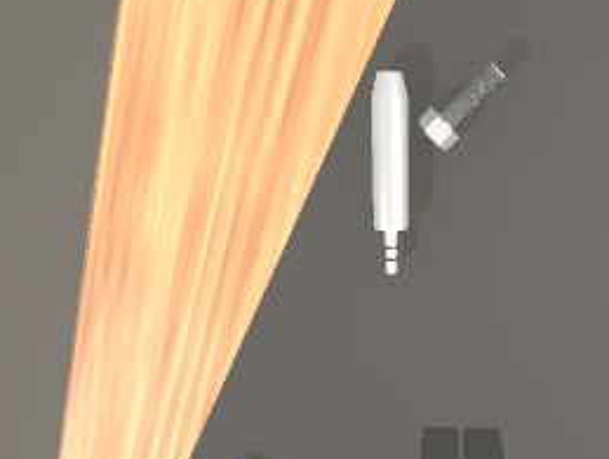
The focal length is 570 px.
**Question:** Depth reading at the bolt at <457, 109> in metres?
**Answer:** 0.151 m

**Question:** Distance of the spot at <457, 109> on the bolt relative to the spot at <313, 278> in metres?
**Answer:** 0.066 m

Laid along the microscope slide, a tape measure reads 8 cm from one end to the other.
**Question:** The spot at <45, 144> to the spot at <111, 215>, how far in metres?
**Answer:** 0.849 m

